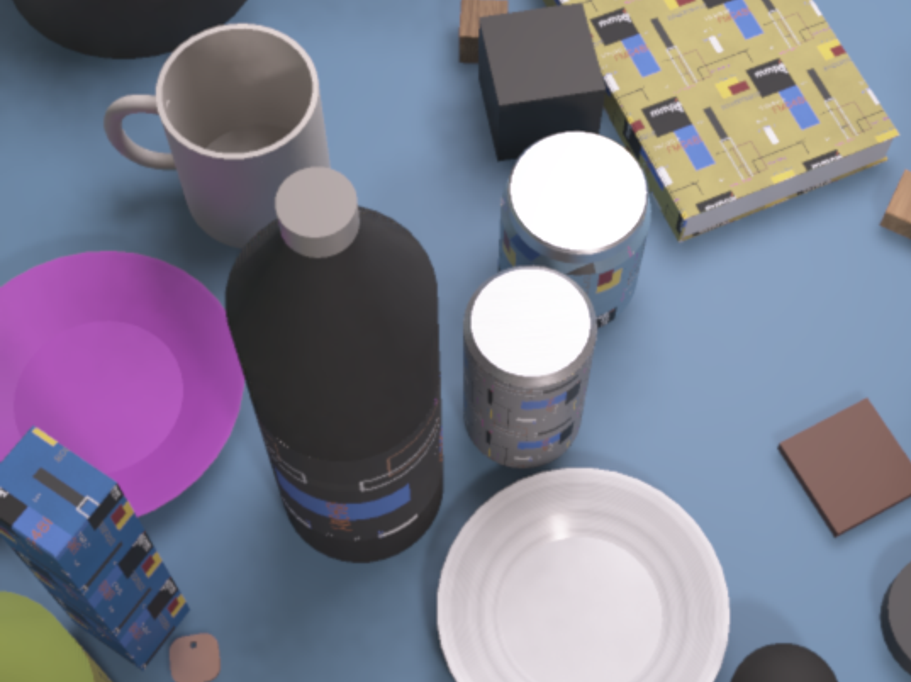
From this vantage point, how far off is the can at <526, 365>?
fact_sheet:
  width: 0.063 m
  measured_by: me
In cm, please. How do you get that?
Actual span = 6.3 cm (as stated)
Edge pixels: (463, 367), (589, 367)
Apparent span = 589 − 463 = 126 px
Focal length ≈ 1580 px
Distance = focal length × actual span / apparent span = 1580 × 6.3 / 126 = 79.0 cm
